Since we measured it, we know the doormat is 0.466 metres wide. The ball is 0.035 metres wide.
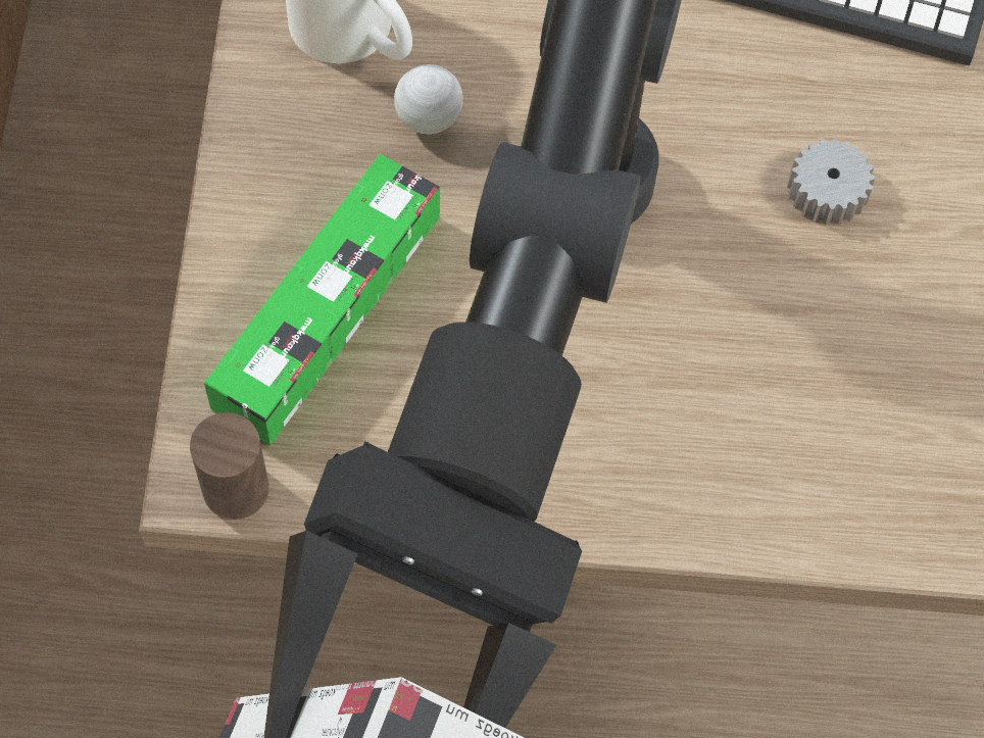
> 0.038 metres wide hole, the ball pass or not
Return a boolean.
True
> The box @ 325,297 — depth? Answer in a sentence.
The camera is 0.963 metres from the box @ 325,297.
